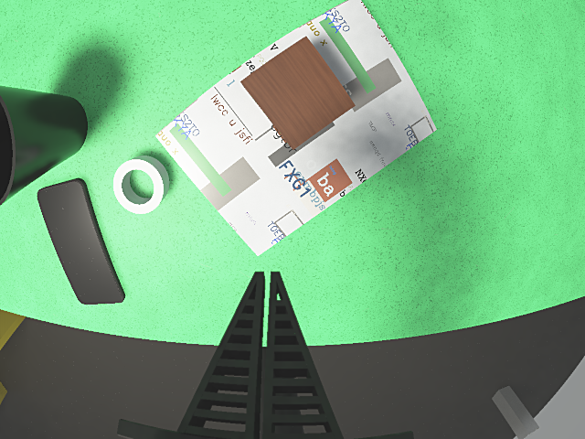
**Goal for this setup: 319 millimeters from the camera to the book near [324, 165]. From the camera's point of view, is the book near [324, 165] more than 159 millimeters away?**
Yes

